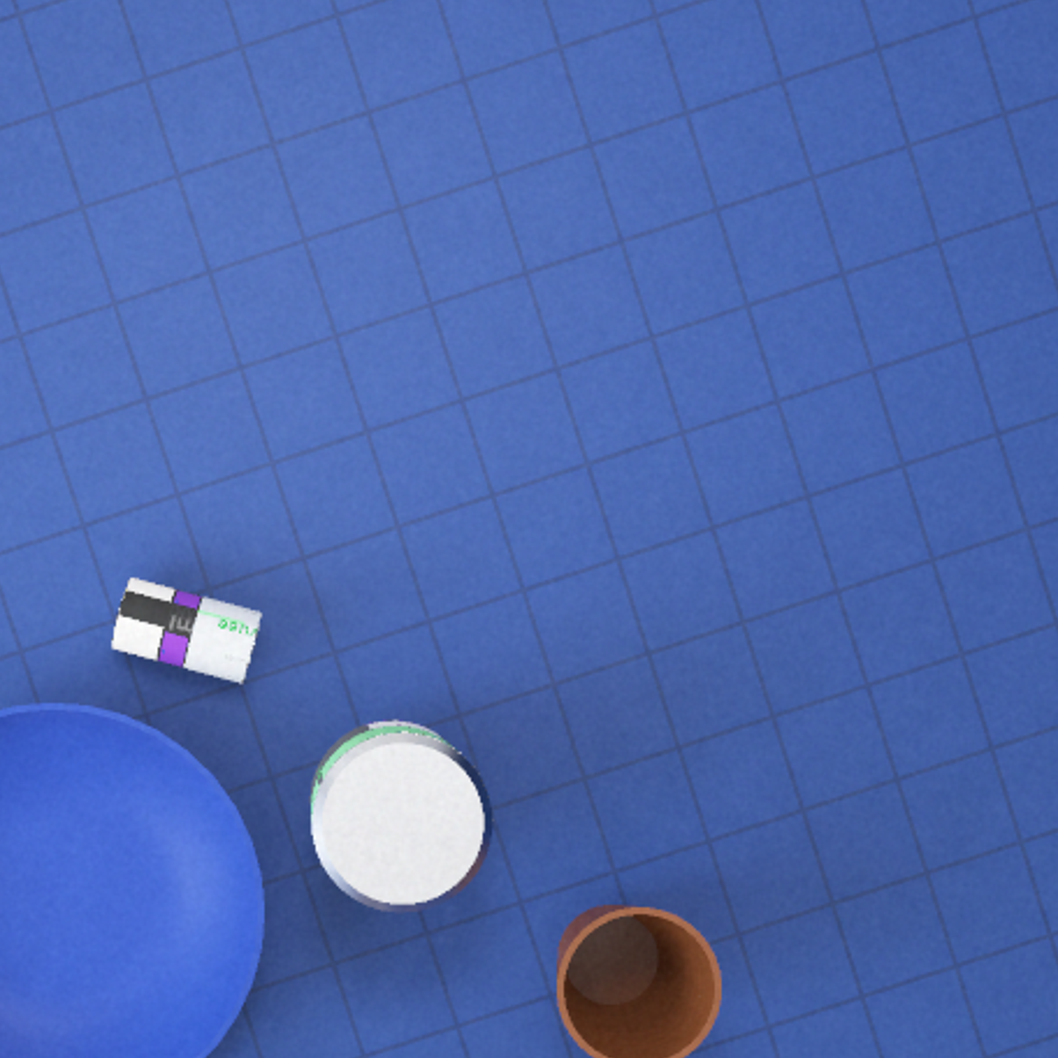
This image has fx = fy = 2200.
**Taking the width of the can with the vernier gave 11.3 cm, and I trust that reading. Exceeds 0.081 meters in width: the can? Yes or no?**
yes

